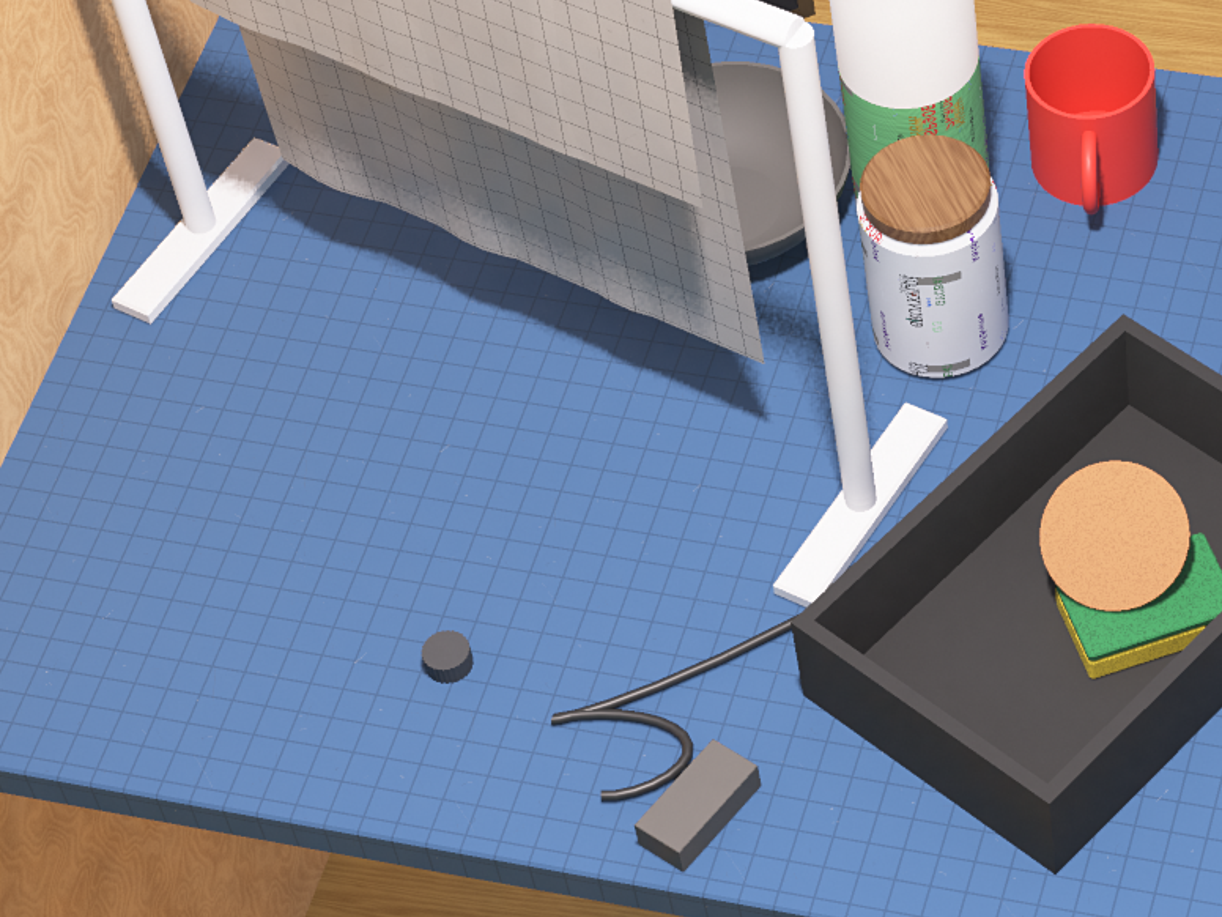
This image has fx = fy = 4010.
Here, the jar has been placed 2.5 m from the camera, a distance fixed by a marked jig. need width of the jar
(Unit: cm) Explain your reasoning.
Distance from the camera = 250.0 cm (from the question)
Edges: (863, 262), (1001, 249)
Size in the image = sqrt((1001 - 863)**2 + (262 - 249)**2) = 139 px
Physical size = distance from the camera * size in the image / focal length = 250.0 * 139 / 4010 = 8.7 cm
